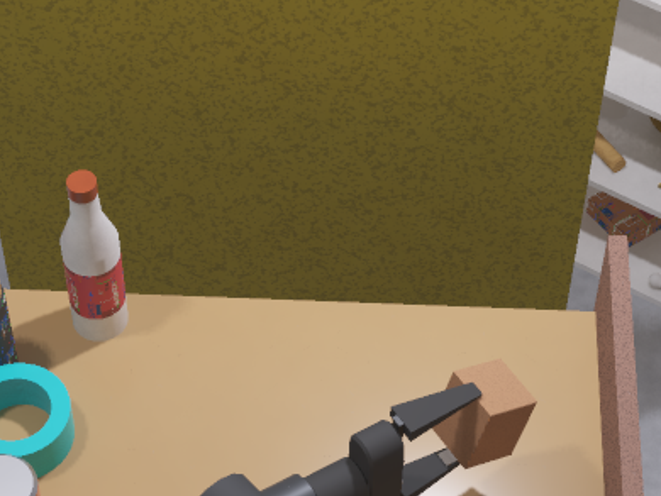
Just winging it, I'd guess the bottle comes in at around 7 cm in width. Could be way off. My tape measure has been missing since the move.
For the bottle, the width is 6 cm.
